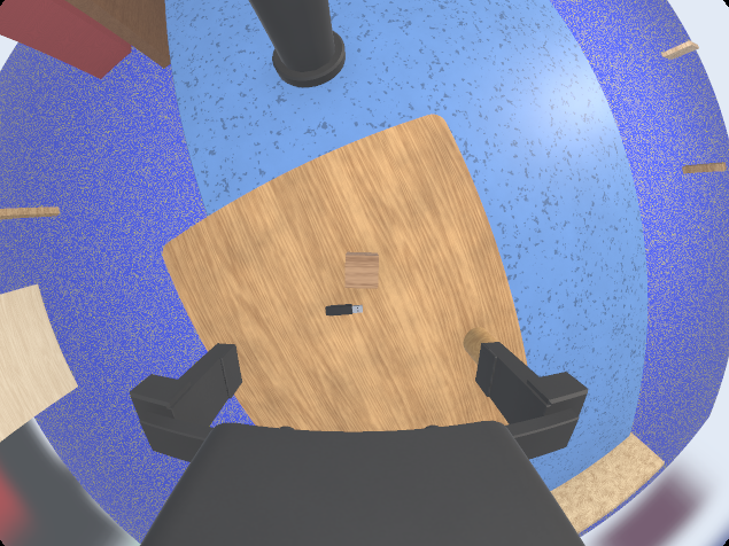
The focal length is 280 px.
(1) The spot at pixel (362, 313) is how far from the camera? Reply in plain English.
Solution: Close to 33.1 cm.
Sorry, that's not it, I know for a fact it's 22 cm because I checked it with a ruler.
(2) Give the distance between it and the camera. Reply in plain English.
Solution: Depth: 22 cm.
